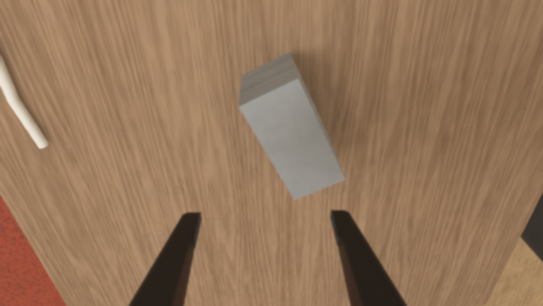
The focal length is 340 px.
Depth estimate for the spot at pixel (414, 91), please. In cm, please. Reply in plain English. About 23.5 centimeters.
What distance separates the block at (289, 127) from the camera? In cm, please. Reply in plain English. The depth is 19.1 centimeters.
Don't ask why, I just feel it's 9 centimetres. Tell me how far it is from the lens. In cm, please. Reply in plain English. I'd say 19.1 centimeters.
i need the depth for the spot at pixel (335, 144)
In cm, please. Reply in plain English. Roughly 25.5 centimeters.
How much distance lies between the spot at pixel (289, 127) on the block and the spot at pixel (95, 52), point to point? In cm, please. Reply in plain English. approx 13 centimeters
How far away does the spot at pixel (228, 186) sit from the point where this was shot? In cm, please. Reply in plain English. 27.2 centimeters or so.
